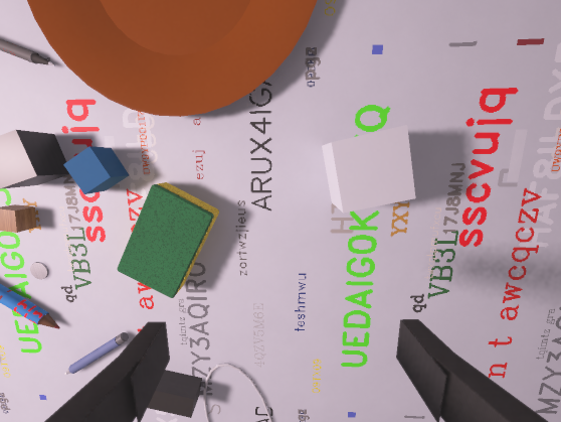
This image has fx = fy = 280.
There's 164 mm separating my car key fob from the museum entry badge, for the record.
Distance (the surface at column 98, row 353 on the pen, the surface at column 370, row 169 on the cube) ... 323 mm
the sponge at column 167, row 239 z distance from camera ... 235 mm
